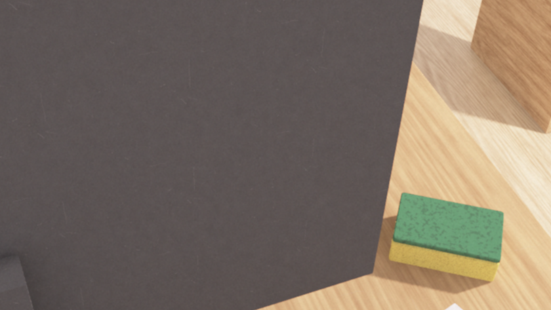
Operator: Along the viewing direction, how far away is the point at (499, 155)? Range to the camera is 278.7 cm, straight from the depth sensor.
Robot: The stated value is 278.7 cm.
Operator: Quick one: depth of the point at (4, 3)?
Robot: The camera is 51.6 cm from the point at (4, 3).
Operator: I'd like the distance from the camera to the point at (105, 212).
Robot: 67 cm.
